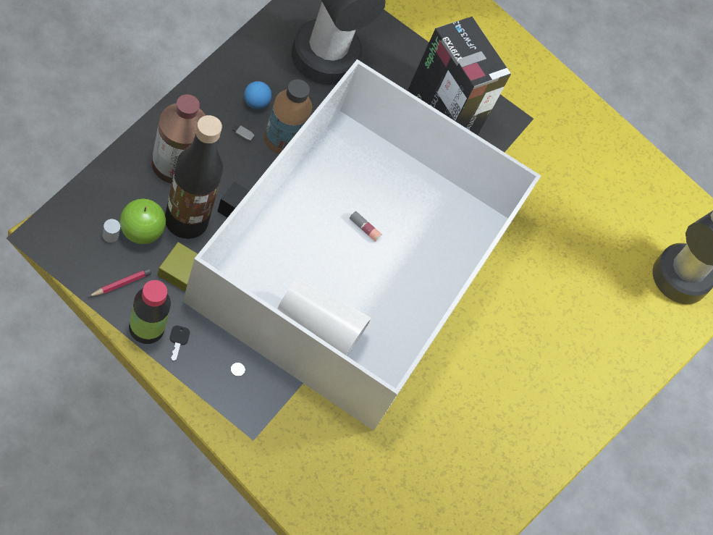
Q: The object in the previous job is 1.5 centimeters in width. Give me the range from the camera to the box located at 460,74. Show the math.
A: Real size ≈ 12.4 cm
Opposite edges: (425, 49), (502, 90)
Apparent size = √((502 - 425)² + (90 - 49)²) = 87 px
Focal length ≈ 1390 px
Distance from the camera = focal length · real size / apparent size = 1390 · 12.4 / 87 = 198.1 cm
